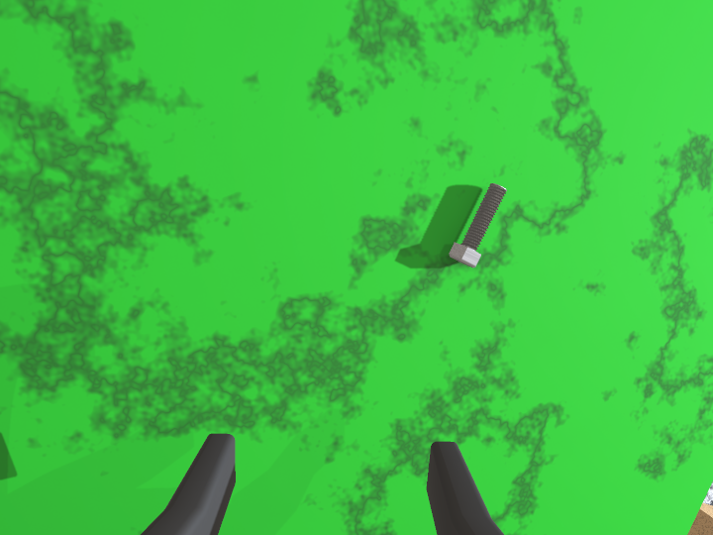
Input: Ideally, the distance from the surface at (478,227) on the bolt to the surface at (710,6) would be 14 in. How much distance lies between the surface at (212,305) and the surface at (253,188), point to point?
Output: 2 in
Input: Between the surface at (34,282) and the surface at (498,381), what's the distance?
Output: 8 in
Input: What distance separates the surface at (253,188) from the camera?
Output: 7.3 in
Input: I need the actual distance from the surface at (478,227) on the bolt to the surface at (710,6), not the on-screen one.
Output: 6.1 in
